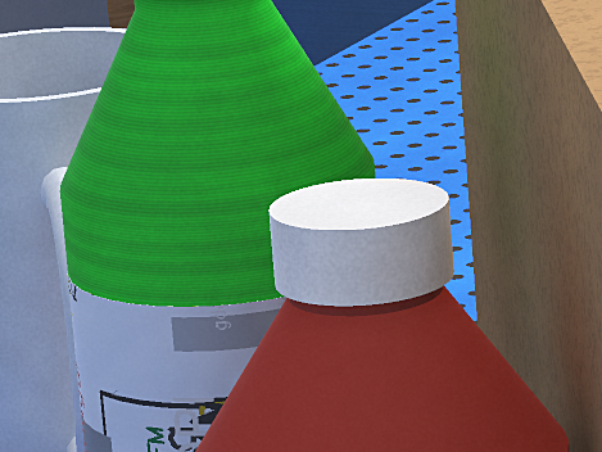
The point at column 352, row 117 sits 133.2 centimeters from the camera.
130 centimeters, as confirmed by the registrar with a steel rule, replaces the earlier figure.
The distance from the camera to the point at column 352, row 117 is 130 centimeters.
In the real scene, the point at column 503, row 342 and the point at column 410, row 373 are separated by 16.2 centimeters, point to point.
